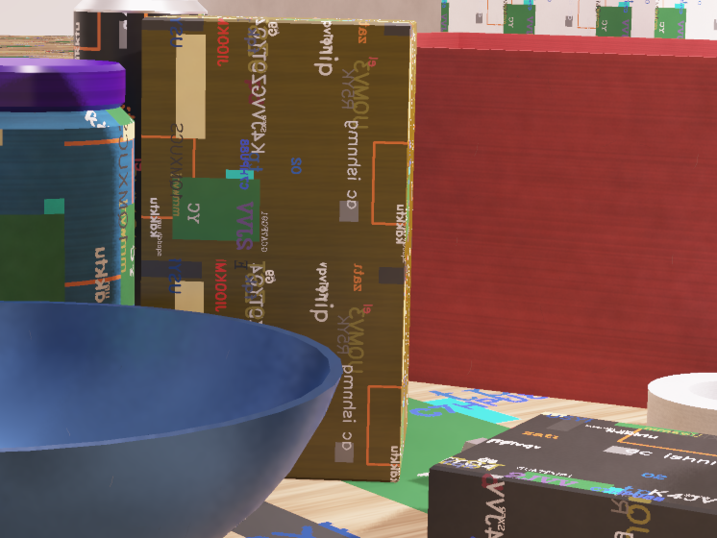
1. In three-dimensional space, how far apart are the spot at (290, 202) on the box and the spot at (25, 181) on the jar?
approx. 11.6 centimetres
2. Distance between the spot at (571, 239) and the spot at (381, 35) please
approx. 15 centimetres
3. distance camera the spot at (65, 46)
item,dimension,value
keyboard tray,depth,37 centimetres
approx. 447.6 centimetres
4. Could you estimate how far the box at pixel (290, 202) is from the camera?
approx. 50.1 centimetres
